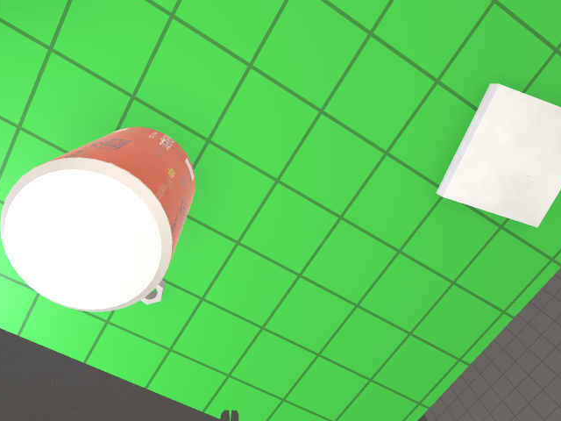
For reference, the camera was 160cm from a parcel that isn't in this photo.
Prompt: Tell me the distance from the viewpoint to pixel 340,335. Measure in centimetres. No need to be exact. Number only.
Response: 32

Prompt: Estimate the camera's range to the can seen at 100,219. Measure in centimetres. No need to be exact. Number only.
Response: 16

